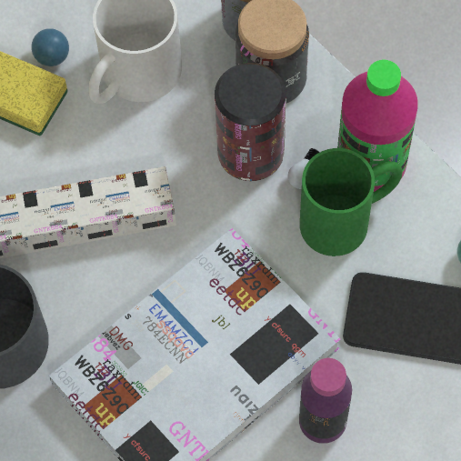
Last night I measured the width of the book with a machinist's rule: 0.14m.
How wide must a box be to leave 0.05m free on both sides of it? 0.24m.
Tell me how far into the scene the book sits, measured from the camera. 1.27m.
